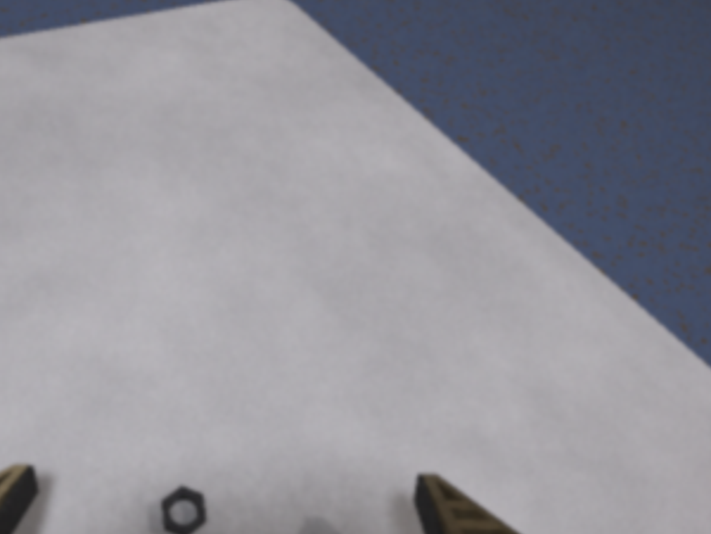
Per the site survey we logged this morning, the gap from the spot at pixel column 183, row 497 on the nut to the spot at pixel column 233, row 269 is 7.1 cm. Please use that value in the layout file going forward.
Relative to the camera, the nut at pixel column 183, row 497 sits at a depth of 10.9 cm.
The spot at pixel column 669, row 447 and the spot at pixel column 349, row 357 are 9.9 cm apart.
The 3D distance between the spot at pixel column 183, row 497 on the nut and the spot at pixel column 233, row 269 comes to 7.1 cm.
